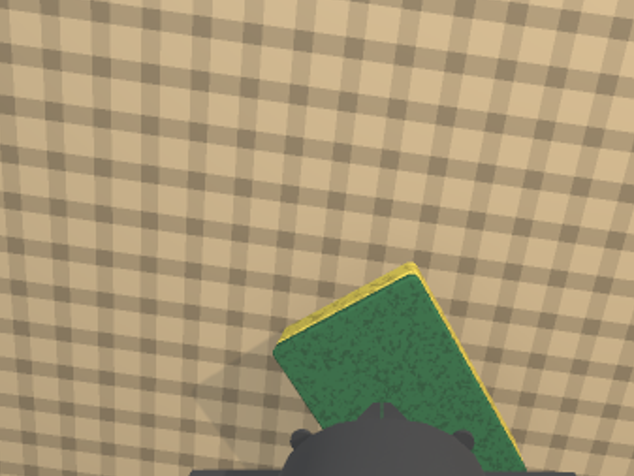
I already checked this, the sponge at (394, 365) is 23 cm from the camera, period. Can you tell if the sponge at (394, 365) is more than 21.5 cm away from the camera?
Yes
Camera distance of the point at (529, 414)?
Around 25.5 cm
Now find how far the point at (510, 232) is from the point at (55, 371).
Around 25.5 cm
